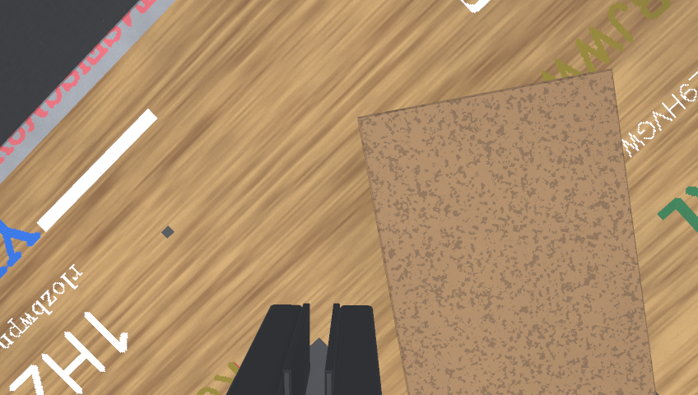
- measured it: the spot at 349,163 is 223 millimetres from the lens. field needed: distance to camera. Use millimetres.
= 223
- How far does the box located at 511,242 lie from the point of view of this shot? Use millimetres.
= 157
